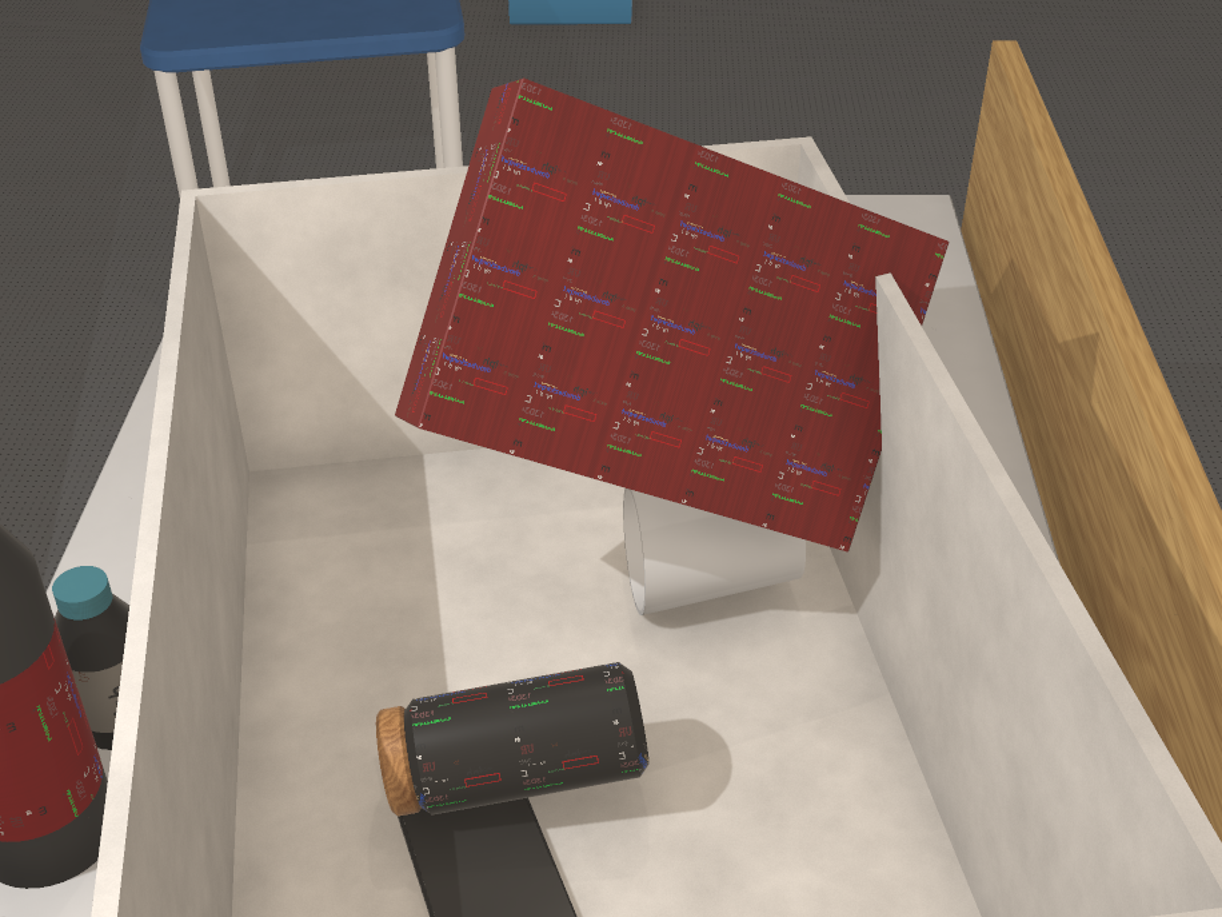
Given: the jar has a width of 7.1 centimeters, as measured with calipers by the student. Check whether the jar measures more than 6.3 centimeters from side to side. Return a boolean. True
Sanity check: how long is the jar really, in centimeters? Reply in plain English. 16.2 centimeters.
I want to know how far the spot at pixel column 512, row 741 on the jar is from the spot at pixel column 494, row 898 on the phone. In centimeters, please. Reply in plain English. Straight line: 9.5 centimeters.
